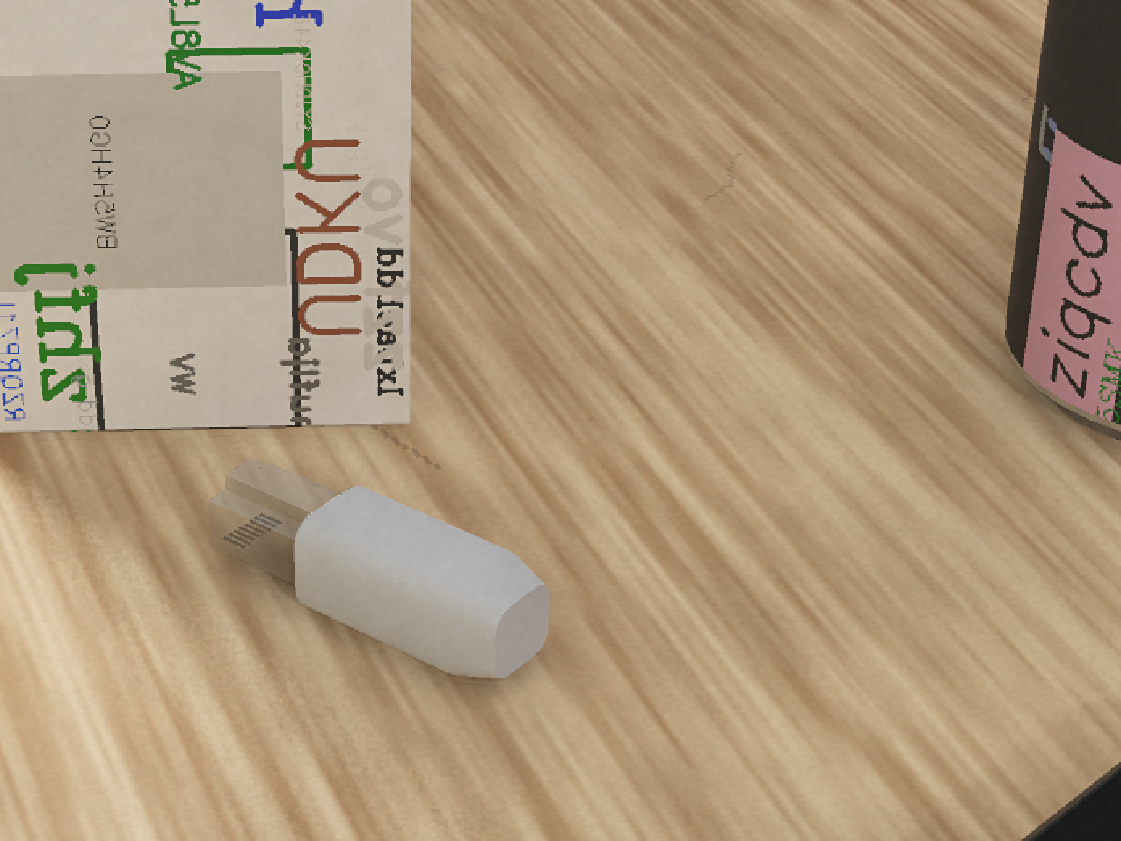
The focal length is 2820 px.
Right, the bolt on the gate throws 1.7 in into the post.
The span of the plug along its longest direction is 2 in.
